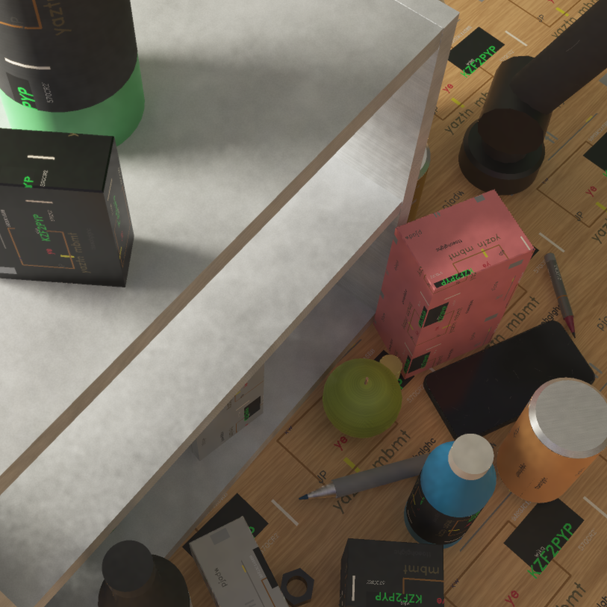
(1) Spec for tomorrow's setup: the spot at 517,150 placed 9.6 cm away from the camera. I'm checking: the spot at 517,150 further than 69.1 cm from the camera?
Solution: Yes
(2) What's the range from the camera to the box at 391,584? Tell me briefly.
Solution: 73.6 cm or so.
